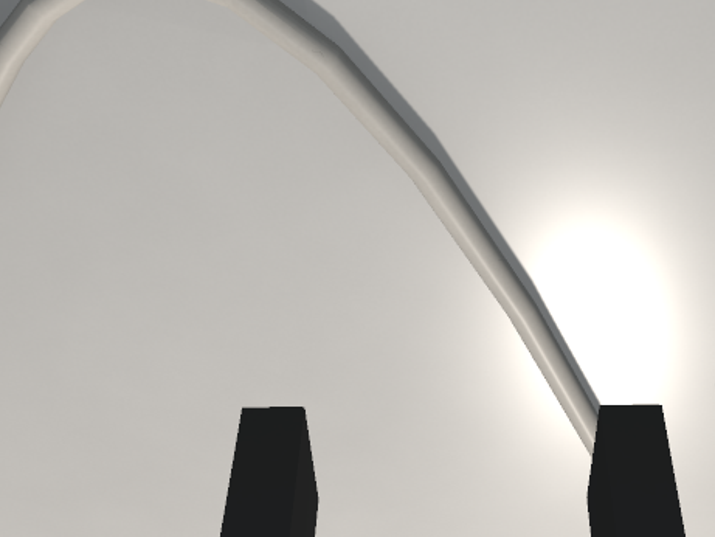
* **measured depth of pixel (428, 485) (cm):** 29.1
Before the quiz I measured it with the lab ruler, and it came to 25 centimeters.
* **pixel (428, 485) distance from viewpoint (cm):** 25
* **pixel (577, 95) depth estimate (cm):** 17.8
